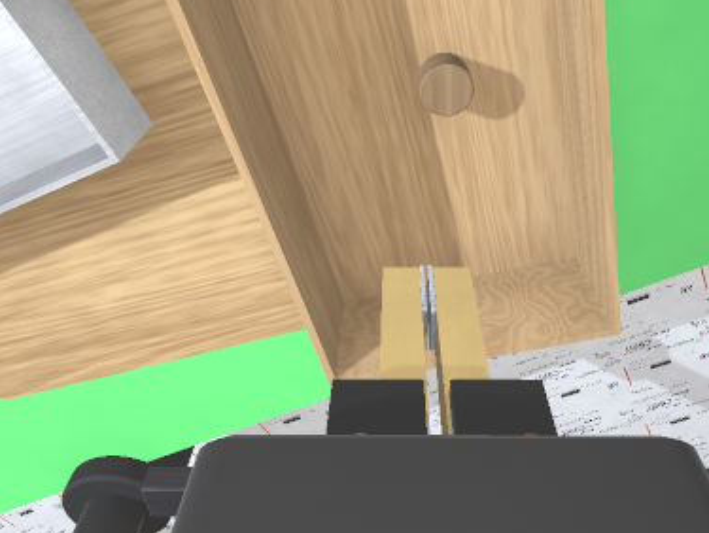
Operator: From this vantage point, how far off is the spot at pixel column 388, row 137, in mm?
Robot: 324 mm.
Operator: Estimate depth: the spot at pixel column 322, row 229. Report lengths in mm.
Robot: 363 mm.
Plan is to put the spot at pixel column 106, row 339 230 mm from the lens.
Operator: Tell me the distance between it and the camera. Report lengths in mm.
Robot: 431 mm.
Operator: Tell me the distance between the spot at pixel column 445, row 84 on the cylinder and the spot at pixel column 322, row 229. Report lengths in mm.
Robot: 125 mm.
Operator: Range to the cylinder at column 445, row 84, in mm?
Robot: 281 mm.
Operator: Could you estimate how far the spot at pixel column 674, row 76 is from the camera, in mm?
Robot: 297 mm.
